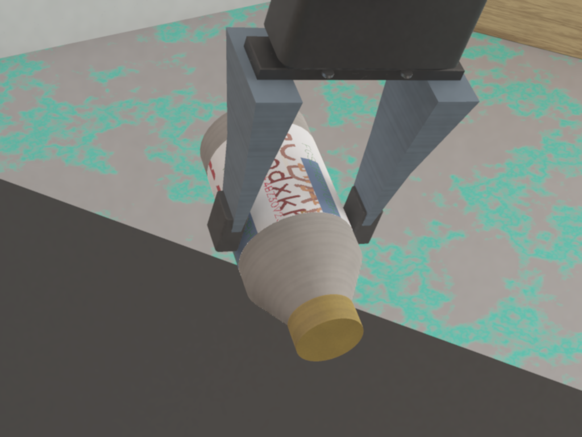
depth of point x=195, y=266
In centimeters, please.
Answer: 87.8 cm
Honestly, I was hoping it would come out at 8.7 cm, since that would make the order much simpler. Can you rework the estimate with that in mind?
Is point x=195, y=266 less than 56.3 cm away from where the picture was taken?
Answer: nope
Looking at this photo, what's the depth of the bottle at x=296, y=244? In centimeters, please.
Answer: 50.3 cm
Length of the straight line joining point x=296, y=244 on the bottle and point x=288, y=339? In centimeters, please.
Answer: 32.4 cm
